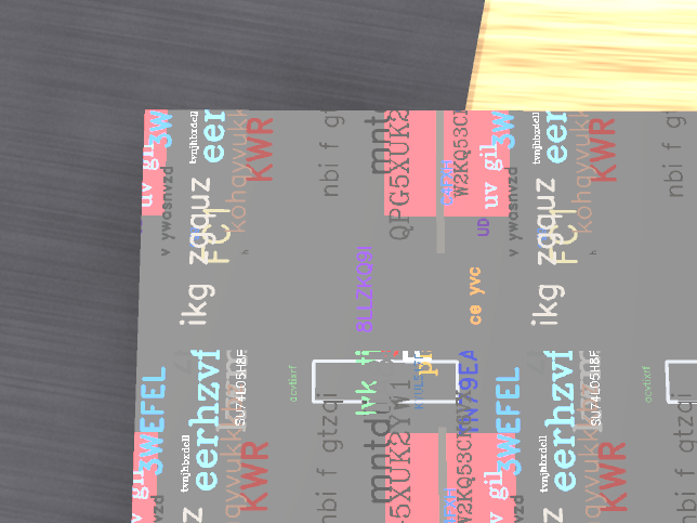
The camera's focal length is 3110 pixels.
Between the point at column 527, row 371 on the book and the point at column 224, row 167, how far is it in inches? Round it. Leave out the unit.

4

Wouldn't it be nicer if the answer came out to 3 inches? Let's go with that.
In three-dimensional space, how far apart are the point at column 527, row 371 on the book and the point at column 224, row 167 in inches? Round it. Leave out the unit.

4

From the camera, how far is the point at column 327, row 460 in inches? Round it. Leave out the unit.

30

